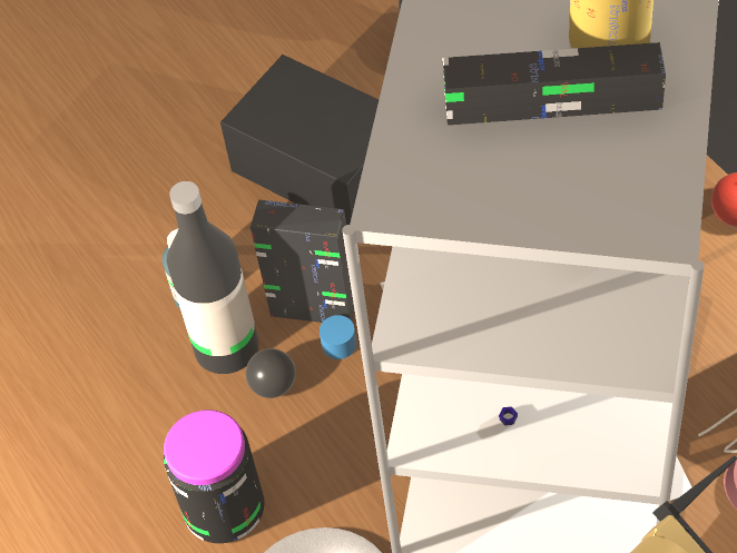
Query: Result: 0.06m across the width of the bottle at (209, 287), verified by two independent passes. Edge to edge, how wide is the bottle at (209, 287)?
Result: 0.06m
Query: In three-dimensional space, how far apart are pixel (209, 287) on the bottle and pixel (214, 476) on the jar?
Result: 0.18m
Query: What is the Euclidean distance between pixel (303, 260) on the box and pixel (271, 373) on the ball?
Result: 0.11m
